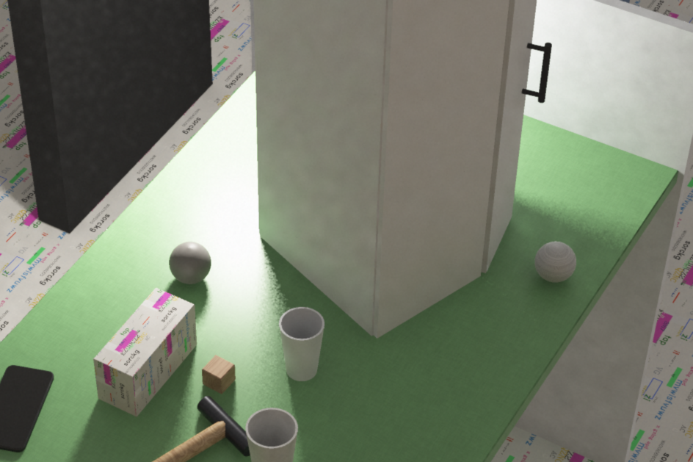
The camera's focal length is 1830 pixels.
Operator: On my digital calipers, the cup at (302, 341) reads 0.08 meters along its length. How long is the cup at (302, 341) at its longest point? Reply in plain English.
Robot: The answer is 0.08 meters.
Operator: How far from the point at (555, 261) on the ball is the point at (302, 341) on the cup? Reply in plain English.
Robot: Straight line: 0.32 meters.
